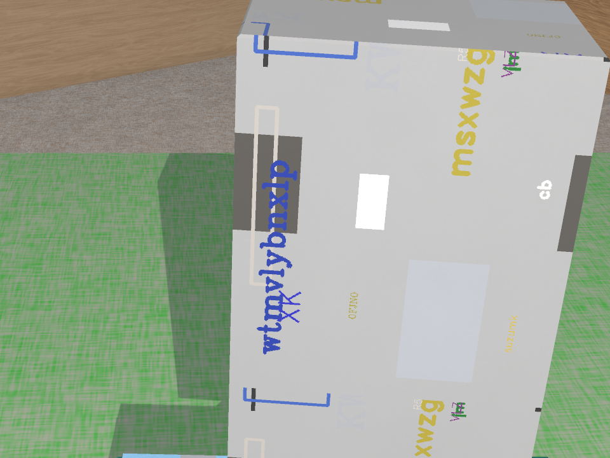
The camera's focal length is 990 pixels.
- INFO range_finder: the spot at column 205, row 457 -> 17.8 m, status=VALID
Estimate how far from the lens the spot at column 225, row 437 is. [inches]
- That's 25.1 inches.
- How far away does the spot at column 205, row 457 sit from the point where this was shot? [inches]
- About 17.8 inches, going by the photo. Is 17.8 m a typo?
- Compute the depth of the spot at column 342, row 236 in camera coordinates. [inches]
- The depth is 11.4 inches.
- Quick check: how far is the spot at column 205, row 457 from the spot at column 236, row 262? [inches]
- Somewhere around 7.3 inches.
